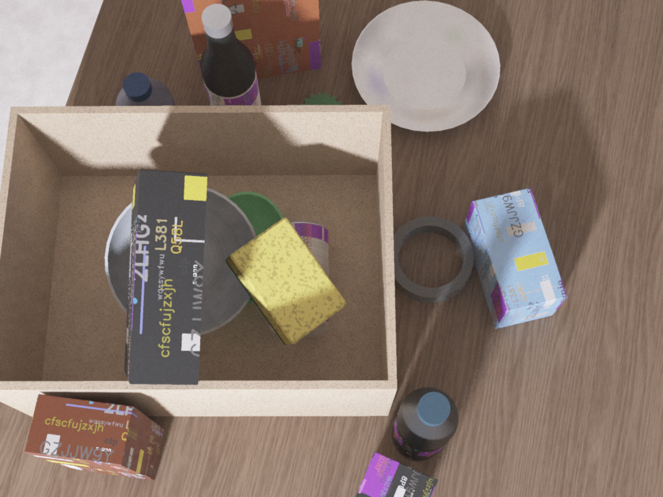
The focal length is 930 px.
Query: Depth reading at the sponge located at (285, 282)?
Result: About 955 mm
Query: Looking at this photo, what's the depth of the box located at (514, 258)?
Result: About 1015 mm
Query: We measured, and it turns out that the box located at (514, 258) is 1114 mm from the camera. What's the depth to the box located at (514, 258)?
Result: 1114 mm
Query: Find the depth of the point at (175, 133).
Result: About 1121 mm
